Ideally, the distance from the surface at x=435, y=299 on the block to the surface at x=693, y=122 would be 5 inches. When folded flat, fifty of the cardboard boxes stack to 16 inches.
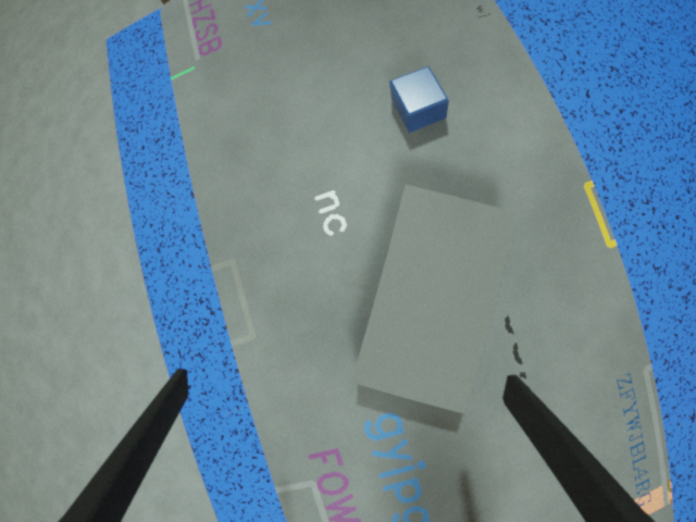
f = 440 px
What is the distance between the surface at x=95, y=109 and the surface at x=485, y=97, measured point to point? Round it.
roughly 50 inches

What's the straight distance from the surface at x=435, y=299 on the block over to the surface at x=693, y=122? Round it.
roughly 9 inches

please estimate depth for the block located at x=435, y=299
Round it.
roughly 8 inches

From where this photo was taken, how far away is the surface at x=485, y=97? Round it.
roughly 10 inches

